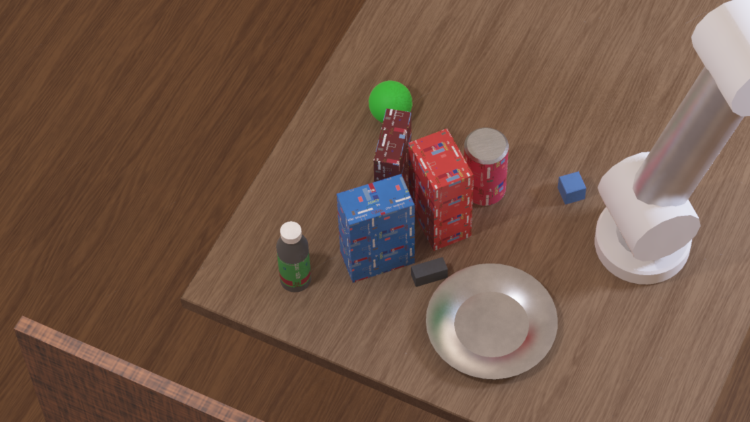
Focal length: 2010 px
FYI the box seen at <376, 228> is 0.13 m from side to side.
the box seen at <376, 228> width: 0.13 m
